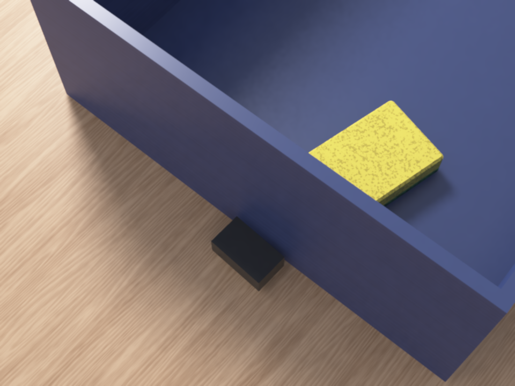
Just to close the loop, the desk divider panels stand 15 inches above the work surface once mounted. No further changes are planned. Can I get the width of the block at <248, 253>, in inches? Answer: 1.3
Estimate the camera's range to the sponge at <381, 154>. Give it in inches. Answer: 26.3
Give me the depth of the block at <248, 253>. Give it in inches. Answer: 25.2
